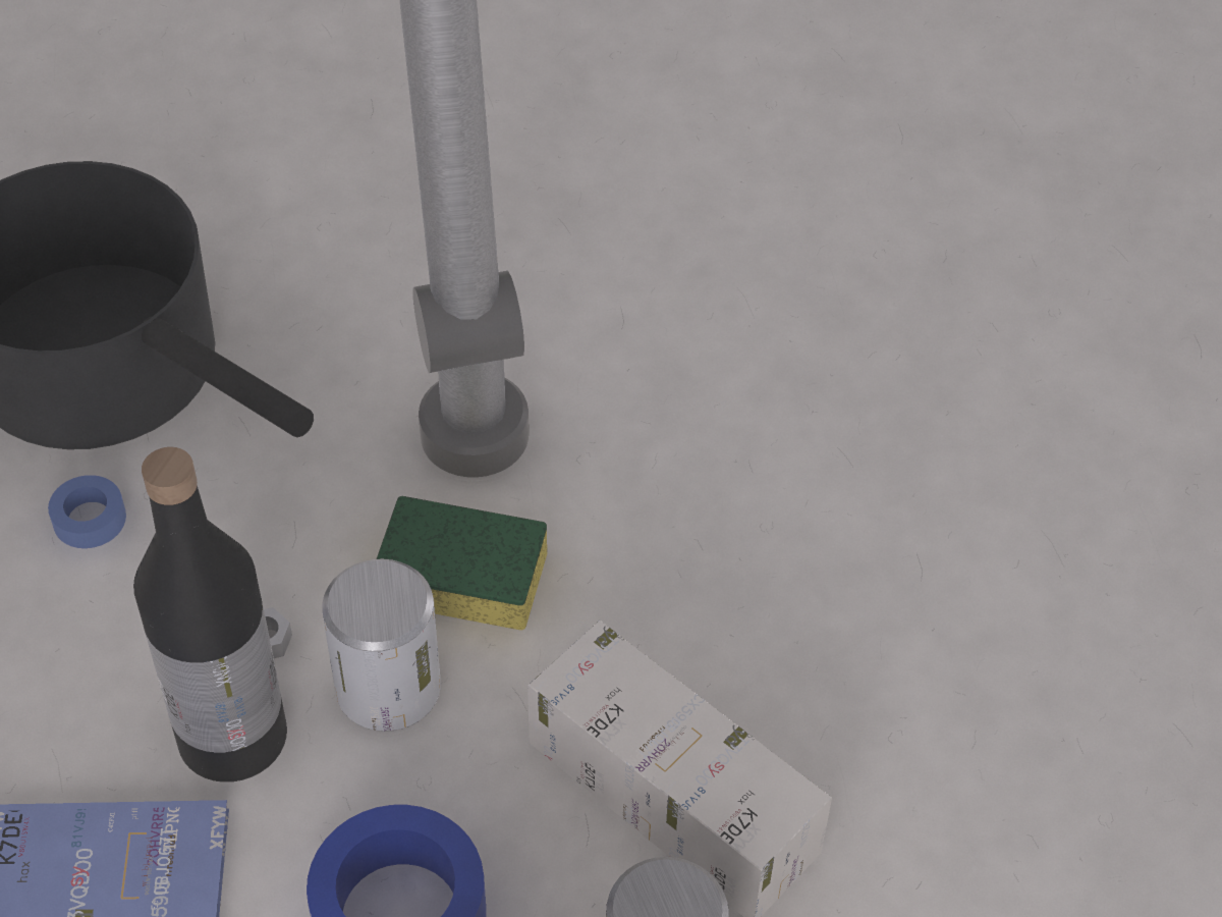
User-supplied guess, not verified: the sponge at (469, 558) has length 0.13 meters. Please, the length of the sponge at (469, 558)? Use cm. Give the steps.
Distance from the camera ≈ 152.5 cm
Endpoints: (381, 547), (540, 577)
Span in pixels = √((540 − 381)² + (577 − 547)²) = 162 px
Focal length ≈ 2120 px
Physical span = distance from the camera × span in pixels / focal length = 152.5 × 162 / 2120 = 11.7 cm
